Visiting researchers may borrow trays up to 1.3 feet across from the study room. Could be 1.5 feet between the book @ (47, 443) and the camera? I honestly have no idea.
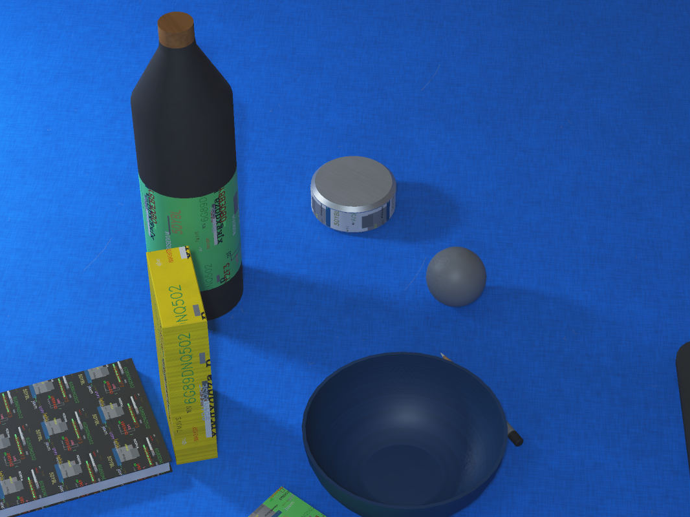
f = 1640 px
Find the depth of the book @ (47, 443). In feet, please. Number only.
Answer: 4.6
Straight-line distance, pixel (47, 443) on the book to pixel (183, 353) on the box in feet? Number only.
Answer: 0.6
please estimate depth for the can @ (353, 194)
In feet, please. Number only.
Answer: 5.3
